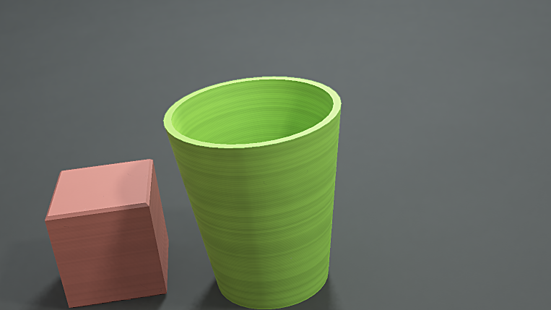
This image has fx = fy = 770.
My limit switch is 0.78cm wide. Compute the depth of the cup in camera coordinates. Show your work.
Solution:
Real size ≈ 5.9 cm
Opposite edges: (187, 192), (333, 192)
Size in pixels = 333 - 187 = 146 px
Distance = focal length × real size / size in pixels = 770 × 5.9 / 146 = 31.1 cm
